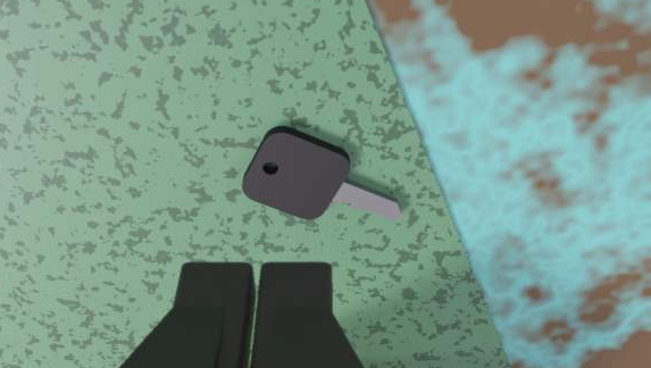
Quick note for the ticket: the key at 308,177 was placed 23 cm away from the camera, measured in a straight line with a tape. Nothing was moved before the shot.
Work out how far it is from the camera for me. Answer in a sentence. The answer is 23 cm.
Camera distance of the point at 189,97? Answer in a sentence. That's 21.7 cm.
